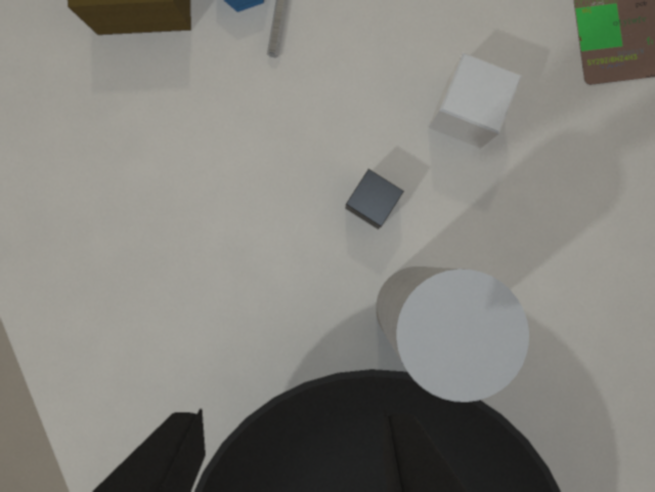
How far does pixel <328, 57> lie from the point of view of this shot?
245 mm.
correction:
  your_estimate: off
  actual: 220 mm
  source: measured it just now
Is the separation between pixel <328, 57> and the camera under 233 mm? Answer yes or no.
Yes.
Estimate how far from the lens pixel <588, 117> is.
216 mm.
